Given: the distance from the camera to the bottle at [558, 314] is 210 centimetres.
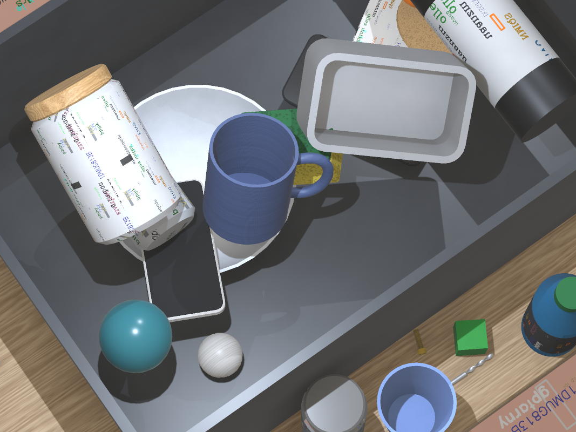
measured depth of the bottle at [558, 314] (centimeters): 210
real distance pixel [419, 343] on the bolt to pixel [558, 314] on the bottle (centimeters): 22
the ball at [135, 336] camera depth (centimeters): 207
